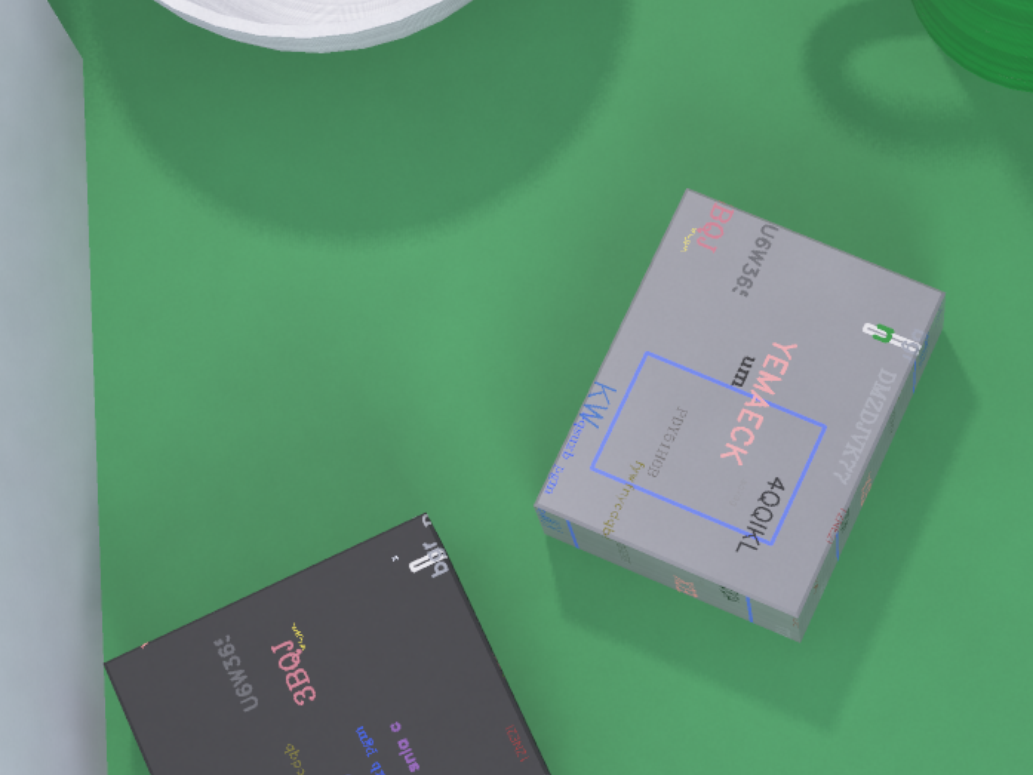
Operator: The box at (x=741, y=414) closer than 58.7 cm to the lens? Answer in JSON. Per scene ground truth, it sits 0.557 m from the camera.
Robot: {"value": true}
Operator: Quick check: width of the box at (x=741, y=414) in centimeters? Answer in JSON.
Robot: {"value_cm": 5.6}
